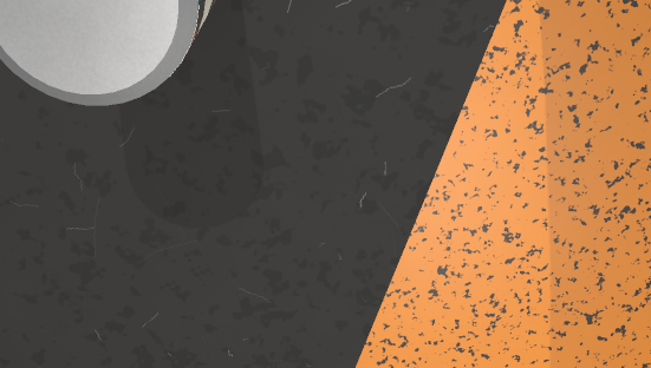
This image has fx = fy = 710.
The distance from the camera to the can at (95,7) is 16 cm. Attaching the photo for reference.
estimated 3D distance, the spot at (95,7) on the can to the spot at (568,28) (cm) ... 21.1
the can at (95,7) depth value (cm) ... 16
